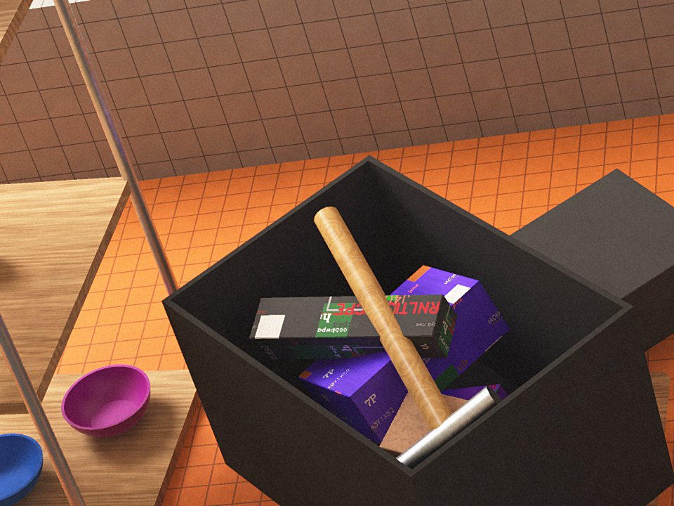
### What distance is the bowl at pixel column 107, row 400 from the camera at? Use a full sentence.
The range from the camera to the bowl at pixel column 107, row 400 is 2.64 m.

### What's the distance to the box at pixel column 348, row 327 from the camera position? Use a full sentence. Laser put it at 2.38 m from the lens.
The depth at the box at pixel column 348, row 327 is 2.38 m.

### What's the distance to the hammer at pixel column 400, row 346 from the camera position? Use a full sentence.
The camera is separated from the hammer at pixel column 400, row 346 by 2.34 m.

